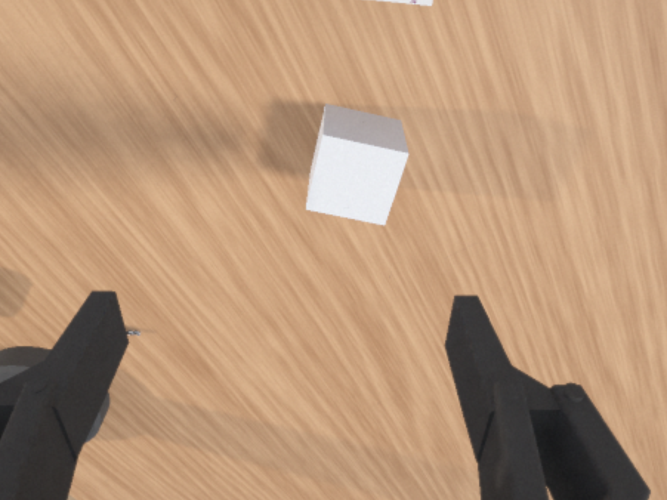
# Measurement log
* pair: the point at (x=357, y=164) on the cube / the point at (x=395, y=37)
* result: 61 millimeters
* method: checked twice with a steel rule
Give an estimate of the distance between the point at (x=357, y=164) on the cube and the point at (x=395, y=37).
61 millimeters.
